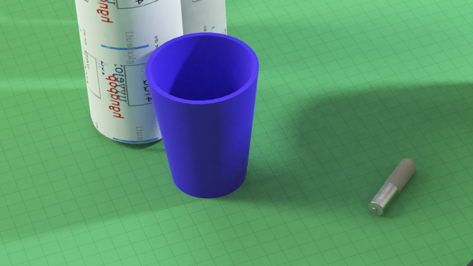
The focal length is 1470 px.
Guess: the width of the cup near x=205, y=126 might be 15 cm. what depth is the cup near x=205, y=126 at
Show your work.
Real size: about 5.7 cm
Edges: (154, 109), (252, 120)
Size in the image = sqrt((252 - 154)^2 + (120 - 109)^2) = 99 px
Depth = focal length * real size / size in the image = 1470 * 5.7 / 99 = 84.6 cm
